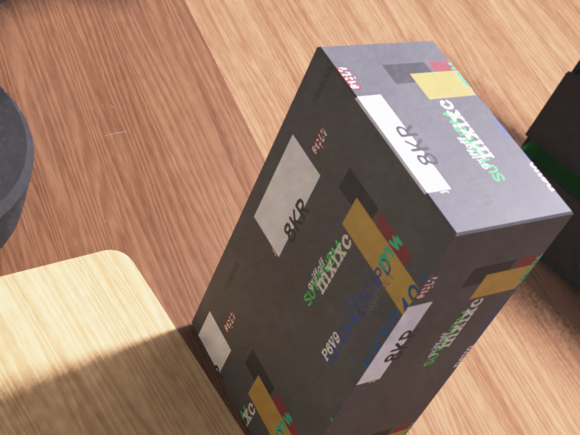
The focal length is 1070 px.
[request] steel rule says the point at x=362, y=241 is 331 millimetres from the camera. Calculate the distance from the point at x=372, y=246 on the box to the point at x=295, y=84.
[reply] 1531 millimetres.
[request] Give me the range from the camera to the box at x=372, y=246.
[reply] 327 millimetres.
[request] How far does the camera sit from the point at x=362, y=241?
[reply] 331 millimetres.
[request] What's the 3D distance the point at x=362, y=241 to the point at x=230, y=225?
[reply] 156 millimetres.
